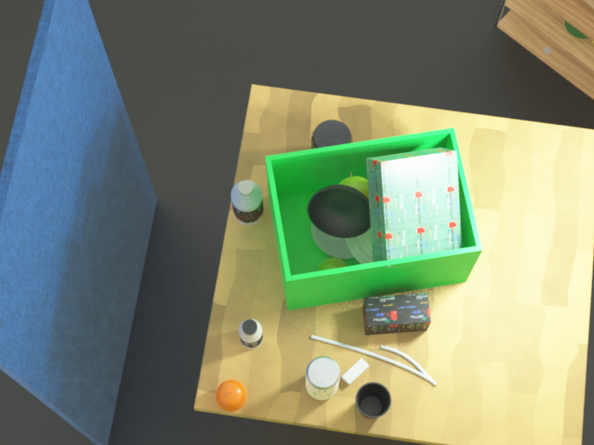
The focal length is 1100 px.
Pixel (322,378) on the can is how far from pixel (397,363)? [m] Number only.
0.2
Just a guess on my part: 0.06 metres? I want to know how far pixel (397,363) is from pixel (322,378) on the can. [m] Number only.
0.2
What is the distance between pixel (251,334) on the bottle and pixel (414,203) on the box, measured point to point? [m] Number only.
0.41
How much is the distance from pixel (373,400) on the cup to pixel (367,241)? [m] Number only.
0.33
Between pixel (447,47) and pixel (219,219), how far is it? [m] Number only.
0.92
